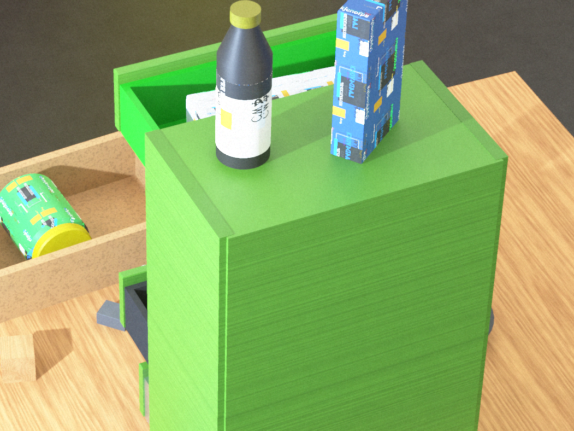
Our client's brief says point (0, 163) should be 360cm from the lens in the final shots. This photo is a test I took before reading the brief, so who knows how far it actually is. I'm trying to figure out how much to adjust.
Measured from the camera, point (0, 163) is 437cm away.
